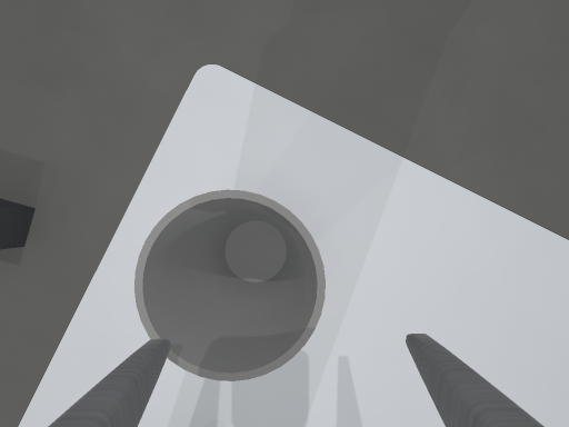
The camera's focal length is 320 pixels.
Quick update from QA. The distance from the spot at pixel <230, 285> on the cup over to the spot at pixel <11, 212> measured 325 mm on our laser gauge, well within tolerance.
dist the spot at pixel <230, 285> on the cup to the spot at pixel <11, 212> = 325 mm.
